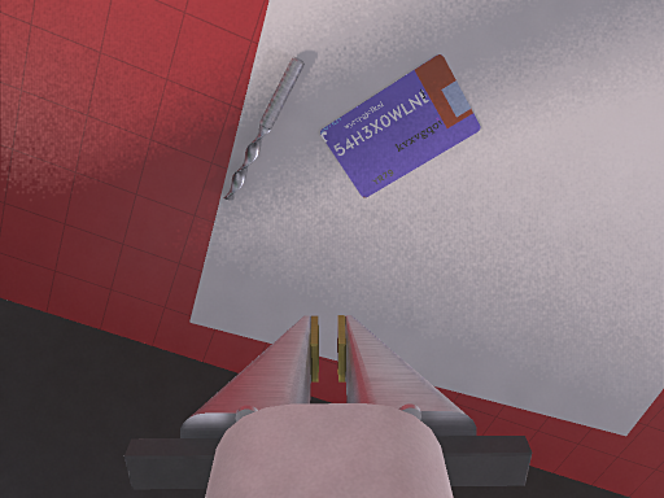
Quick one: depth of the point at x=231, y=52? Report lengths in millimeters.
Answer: 320 mm
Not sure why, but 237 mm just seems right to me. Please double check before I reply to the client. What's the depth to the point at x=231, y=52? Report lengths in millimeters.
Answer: 320 mm
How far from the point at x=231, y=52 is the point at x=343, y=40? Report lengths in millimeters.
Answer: 65 mm
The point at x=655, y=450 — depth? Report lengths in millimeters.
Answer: 467 mm
